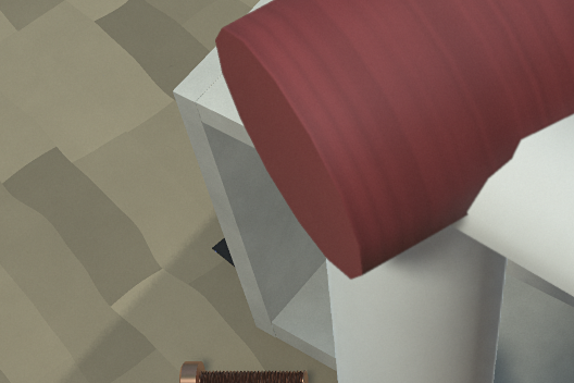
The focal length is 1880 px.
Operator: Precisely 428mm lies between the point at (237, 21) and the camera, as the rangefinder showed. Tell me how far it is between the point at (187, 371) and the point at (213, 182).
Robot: 124mm.
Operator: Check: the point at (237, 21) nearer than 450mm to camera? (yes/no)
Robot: Yes.
